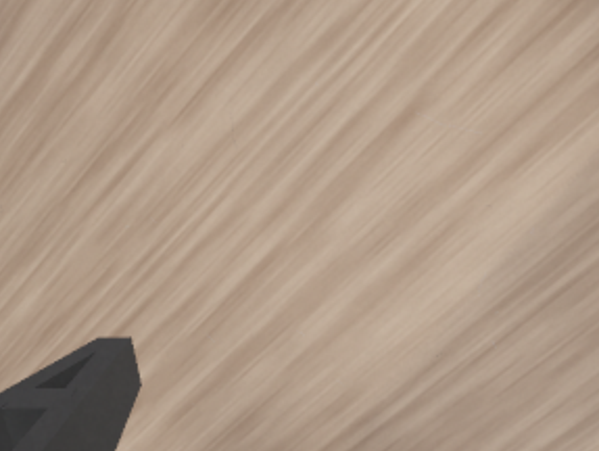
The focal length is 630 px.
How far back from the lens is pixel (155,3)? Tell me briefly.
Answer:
193 mm from the camera.
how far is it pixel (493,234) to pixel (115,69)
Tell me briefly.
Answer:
It's about 127 mm.
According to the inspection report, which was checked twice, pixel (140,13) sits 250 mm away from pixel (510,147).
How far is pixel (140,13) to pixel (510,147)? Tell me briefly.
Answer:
Straight line: 250 mm.
